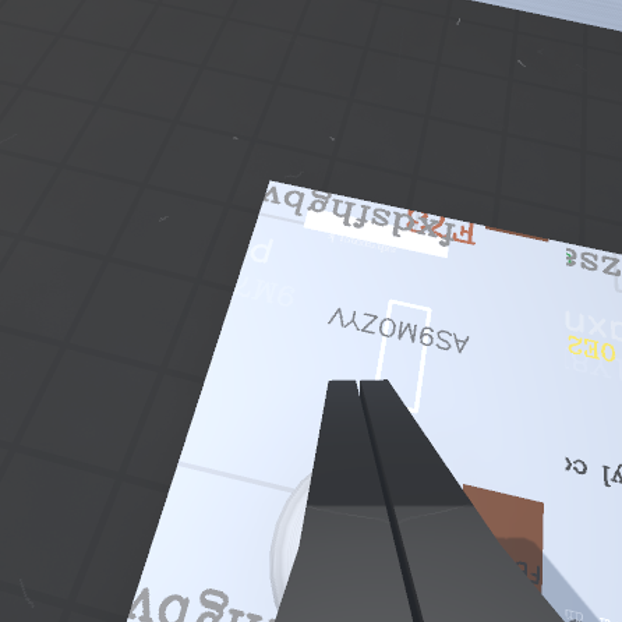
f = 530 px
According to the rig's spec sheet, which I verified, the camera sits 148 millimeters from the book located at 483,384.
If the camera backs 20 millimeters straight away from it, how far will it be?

168 millimeters

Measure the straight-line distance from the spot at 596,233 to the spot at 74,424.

About 177 millimeters

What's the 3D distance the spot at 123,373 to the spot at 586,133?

About 188 millimeters

